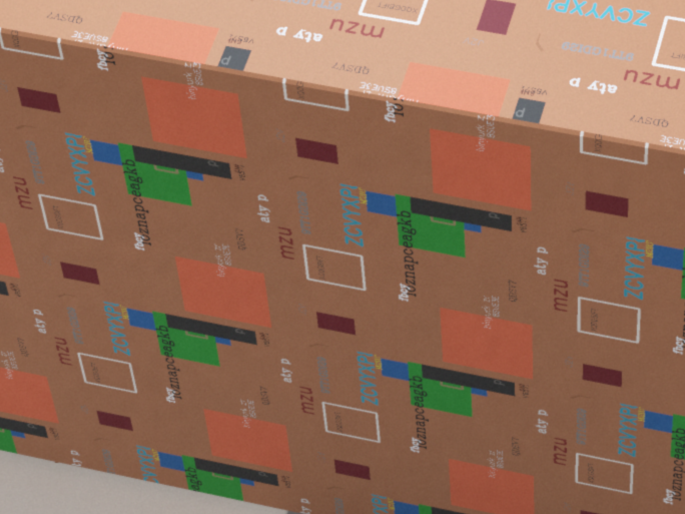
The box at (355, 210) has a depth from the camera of 64.7 centimetres.
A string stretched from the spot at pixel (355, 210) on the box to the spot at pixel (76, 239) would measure 8.5 centimetres.
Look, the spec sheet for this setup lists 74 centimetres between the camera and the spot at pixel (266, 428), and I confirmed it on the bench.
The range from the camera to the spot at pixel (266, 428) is 74 centimetres.
